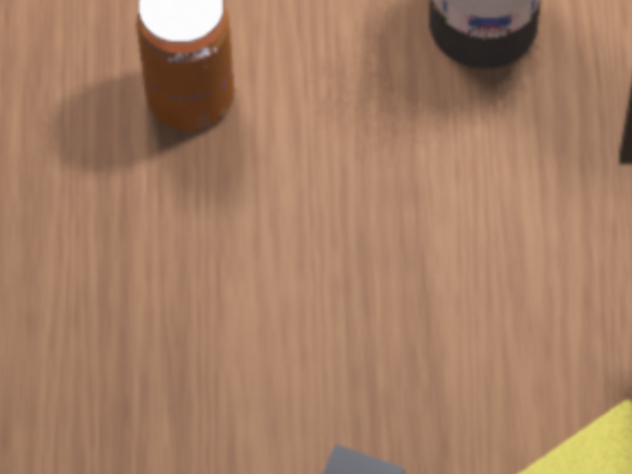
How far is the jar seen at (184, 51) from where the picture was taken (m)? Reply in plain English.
Its depth is about 1.76 m.
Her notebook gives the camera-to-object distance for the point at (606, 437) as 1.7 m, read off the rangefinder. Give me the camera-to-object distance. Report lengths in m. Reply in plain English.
The depth is 1.7 m.
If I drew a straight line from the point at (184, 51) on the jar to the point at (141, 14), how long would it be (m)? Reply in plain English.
I get 0.04 m.
